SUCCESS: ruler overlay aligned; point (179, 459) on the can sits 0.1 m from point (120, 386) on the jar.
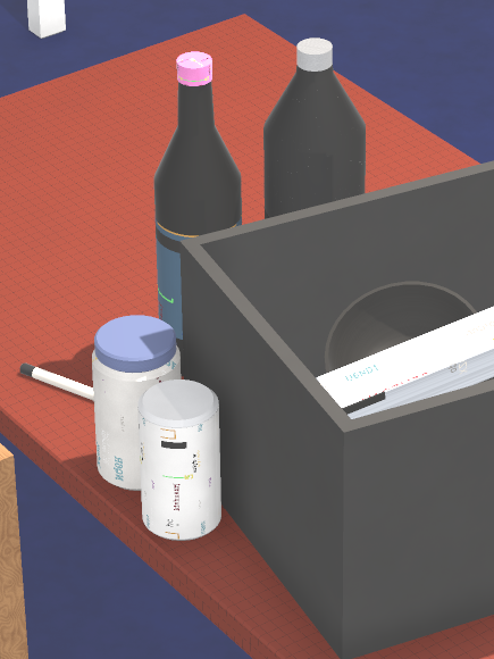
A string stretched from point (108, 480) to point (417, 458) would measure 0.4 m.
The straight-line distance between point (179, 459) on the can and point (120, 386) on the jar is 0.1 m.
